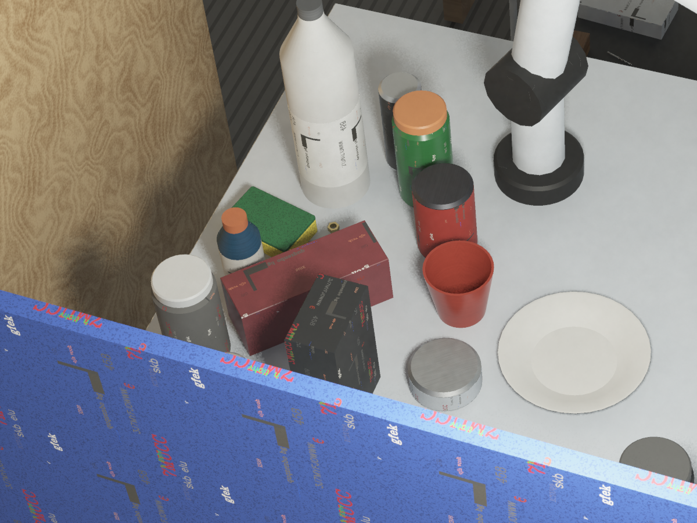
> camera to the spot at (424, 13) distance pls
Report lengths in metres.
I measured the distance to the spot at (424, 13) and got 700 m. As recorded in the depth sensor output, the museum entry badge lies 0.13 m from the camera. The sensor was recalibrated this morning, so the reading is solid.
About 3.88 m, going by the photo. Is 700 m a typo?
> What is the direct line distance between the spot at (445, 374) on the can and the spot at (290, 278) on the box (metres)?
0.22 m
